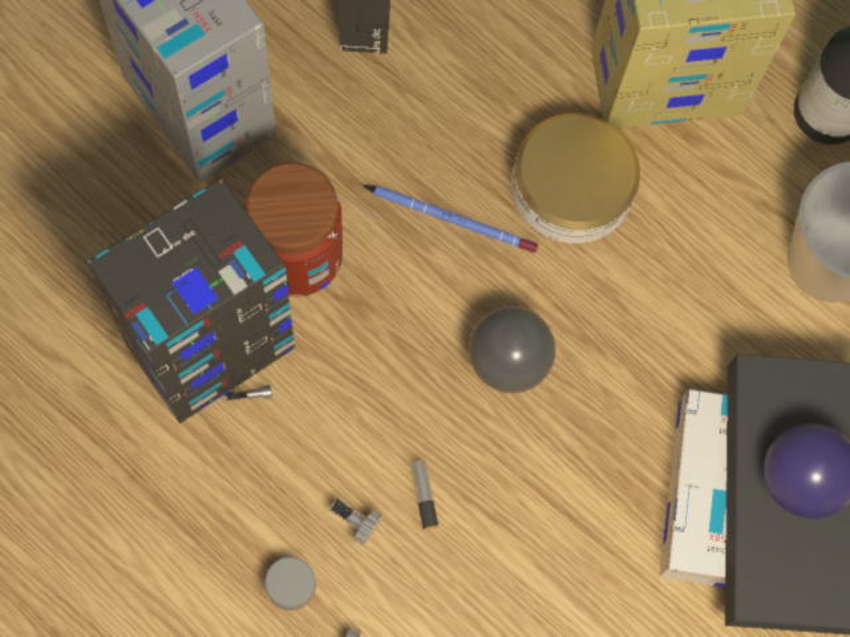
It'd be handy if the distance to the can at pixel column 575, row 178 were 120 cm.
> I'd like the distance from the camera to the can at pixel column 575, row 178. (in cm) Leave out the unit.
109
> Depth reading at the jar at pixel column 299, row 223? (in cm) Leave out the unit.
100.7
